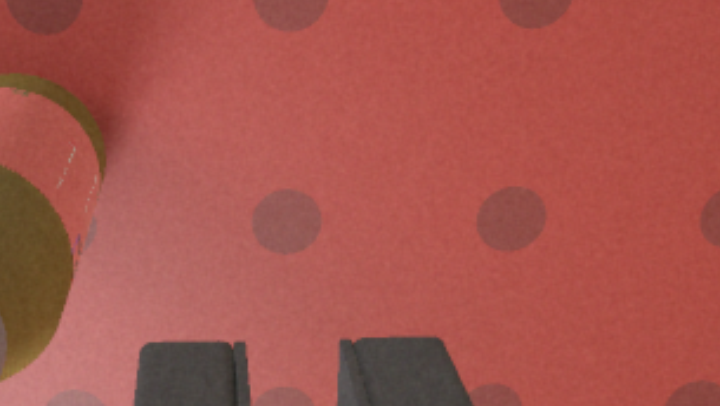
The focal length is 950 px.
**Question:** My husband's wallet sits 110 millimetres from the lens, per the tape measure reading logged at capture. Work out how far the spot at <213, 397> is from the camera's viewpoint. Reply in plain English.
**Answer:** It's roughly 102 millimetres from the lens.

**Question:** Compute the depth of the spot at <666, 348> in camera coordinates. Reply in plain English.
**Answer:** Approximately 277 millimetres.

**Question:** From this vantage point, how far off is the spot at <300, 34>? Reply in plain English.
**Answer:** Somewhere near 230 millimetres.

